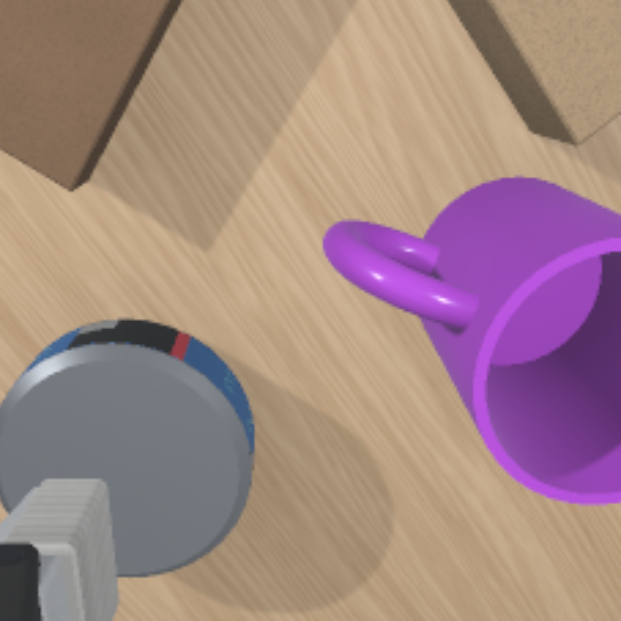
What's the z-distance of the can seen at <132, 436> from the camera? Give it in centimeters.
About 26.2 cm.
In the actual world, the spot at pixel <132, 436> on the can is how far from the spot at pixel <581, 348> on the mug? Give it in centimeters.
About 15 cm.
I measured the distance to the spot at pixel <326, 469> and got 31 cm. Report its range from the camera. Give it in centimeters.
31 cm.
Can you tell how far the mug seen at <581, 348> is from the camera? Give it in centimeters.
About 28.3 cm.
